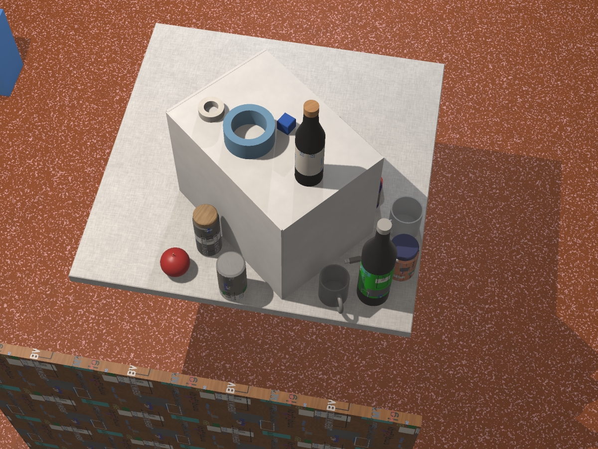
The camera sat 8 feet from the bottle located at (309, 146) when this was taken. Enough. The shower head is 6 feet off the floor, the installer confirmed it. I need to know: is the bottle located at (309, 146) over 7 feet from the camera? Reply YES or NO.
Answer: YES
